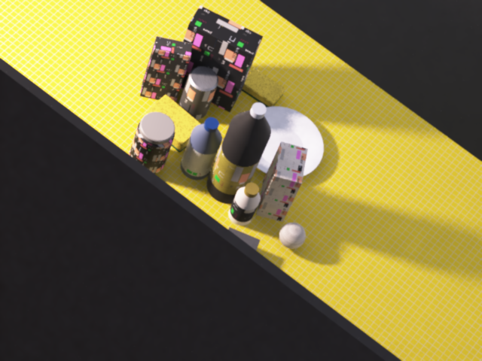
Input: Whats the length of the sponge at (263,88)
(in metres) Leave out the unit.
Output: 0.09
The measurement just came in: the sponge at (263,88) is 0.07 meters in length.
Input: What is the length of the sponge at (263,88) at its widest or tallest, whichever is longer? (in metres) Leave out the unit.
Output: 0.07
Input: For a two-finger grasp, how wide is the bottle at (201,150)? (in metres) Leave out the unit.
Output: 0.05
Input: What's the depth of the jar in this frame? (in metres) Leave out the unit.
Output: 2.75
